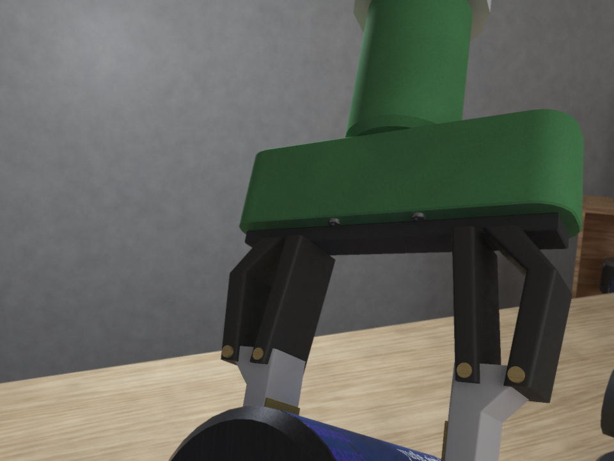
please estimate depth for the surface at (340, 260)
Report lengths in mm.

2887

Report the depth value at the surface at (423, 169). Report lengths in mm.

216

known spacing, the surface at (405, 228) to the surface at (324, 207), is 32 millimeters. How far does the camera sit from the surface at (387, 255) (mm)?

2930

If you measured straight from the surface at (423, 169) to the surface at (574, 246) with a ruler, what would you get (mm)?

3408

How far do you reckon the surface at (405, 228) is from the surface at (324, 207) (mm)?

32

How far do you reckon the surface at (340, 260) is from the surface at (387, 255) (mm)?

246

